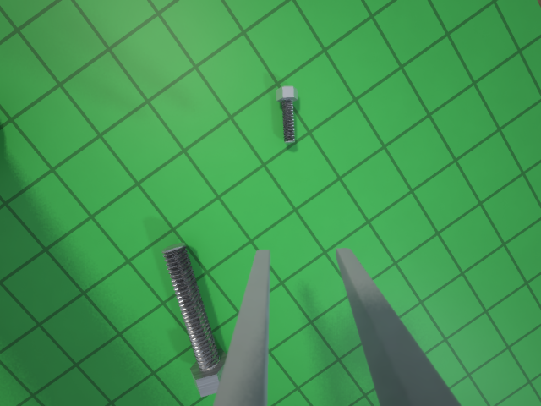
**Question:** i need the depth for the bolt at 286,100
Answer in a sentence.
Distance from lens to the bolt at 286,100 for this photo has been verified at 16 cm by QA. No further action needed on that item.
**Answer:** The depth is 16 cm.

